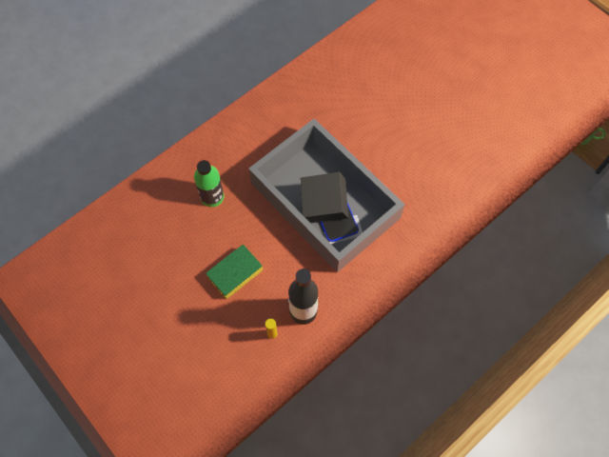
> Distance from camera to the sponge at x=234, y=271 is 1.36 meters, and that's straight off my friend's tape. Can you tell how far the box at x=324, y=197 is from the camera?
1.37 meters.
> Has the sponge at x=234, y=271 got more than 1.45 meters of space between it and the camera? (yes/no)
No.
